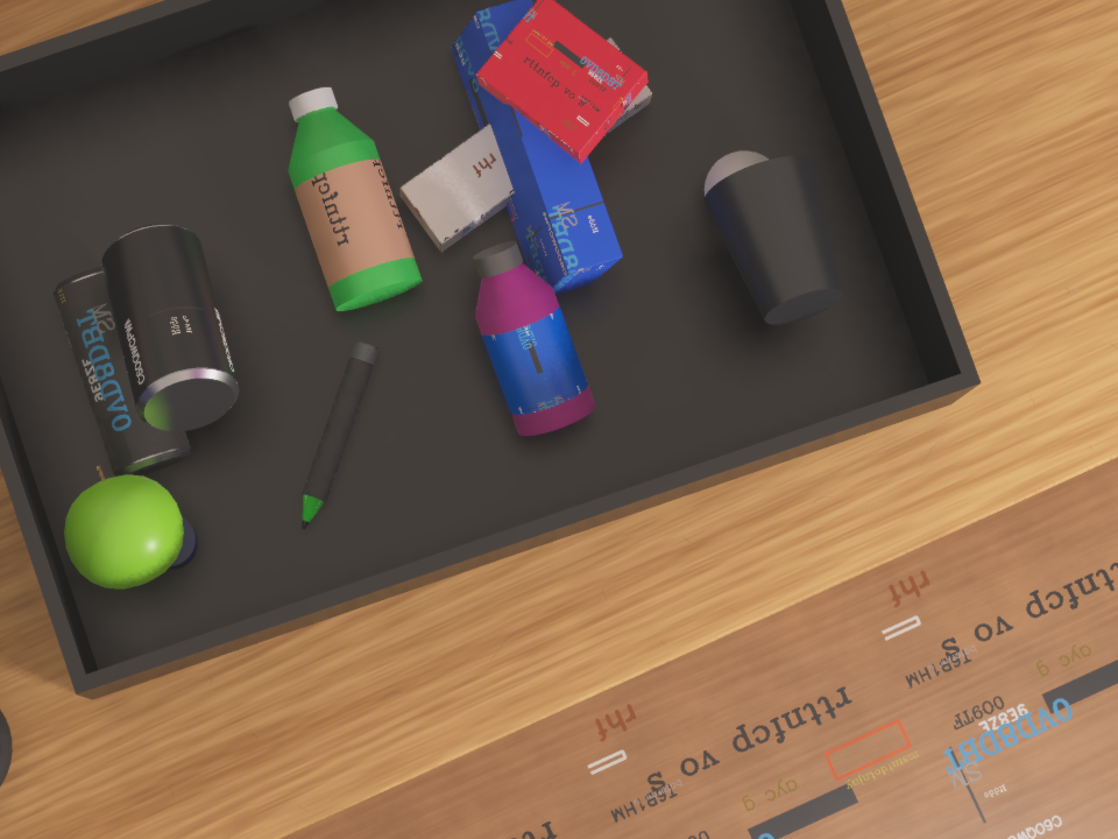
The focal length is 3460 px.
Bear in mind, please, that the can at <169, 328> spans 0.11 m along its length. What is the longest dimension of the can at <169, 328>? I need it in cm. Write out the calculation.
Physical span = 11.0 cm (given)
So the length is 11.0 cm.
